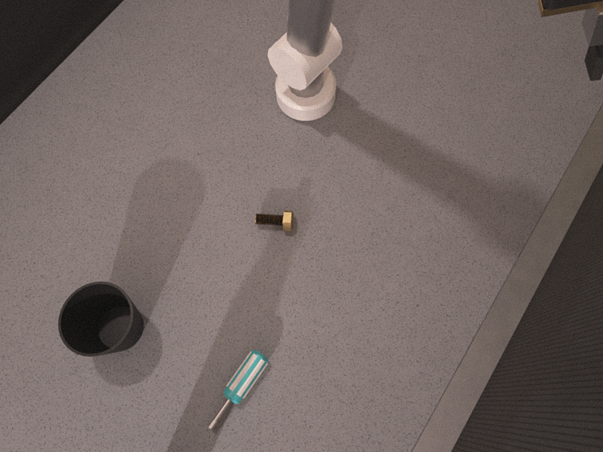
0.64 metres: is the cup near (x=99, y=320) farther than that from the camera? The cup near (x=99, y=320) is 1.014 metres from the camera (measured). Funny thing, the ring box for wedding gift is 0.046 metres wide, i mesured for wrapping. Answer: yes
